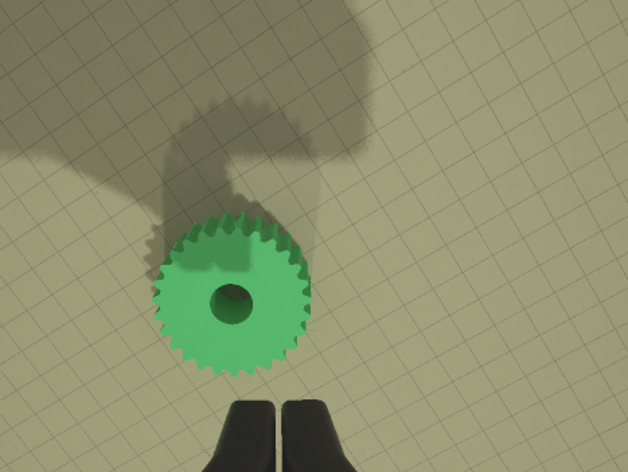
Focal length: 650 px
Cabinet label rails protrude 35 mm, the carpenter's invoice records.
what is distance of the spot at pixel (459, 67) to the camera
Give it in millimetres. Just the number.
181
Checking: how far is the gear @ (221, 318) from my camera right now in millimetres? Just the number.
184
